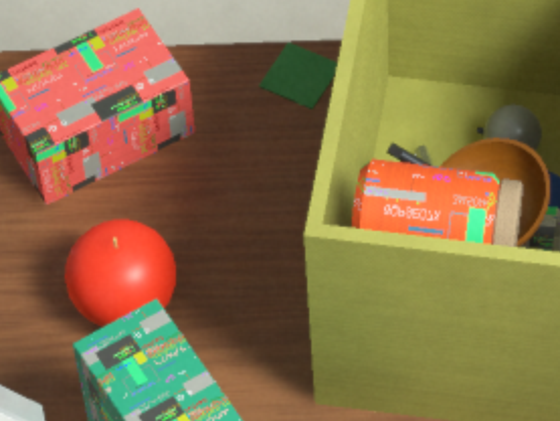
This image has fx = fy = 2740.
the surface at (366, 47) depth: 1.92 m
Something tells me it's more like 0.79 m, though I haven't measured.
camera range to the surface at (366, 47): 1.92 m
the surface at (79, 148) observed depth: 2.02 m
